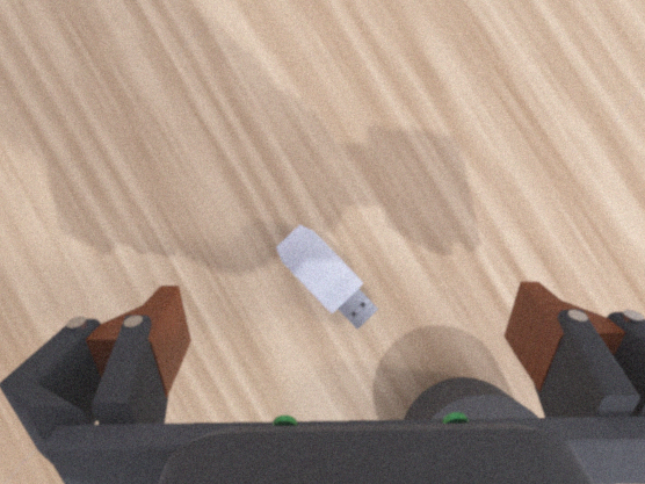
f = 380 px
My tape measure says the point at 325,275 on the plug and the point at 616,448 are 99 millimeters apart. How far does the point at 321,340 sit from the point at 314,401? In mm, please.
Approx. 25 millimeters.
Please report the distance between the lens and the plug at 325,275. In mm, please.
Approx. 153 millimeters.
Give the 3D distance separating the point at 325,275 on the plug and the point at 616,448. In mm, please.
99 millimeters.
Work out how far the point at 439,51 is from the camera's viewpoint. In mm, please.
Approx. 169 millimeters.
